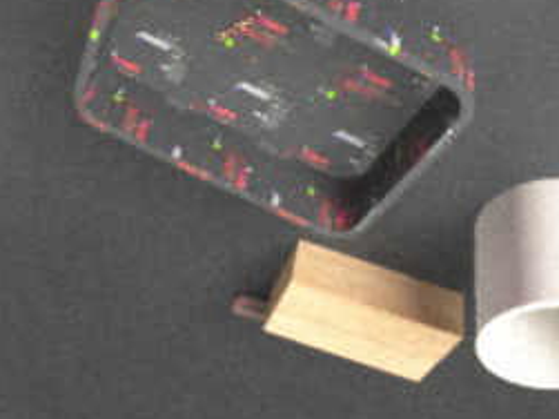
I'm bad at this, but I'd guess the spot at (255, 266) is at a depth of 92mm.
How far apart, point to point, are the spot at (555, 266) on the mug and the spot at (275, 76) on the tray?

167mm.

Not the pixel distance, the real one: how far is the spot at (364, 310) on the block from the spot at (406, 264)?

44mm.

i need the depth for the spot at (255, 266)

475mm.

